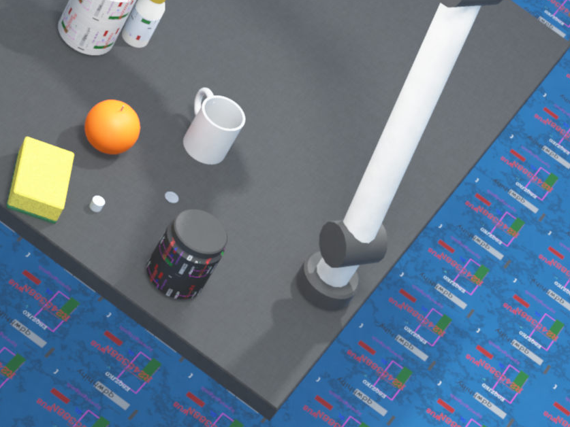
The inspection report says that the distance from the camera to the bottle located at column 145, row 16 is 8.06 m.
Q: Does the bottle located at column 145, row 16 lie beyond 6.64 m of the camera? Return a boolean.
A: true
